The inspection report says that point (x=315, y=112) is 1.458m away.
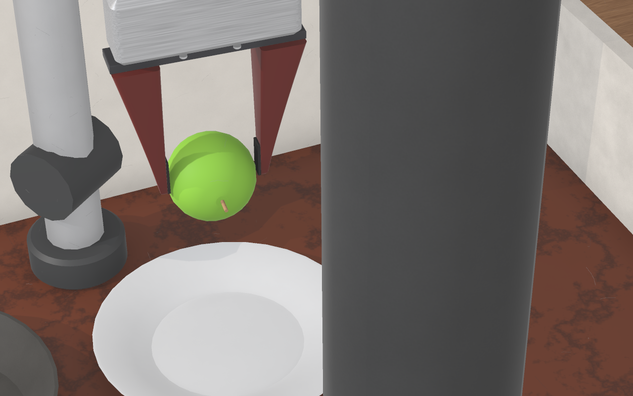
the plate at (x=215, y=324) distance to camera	1.272m
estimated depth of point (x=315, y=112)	1.458m
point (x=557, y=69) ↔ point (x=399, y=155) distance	0.988m
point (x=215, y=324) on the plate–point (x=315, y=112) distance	0.277m
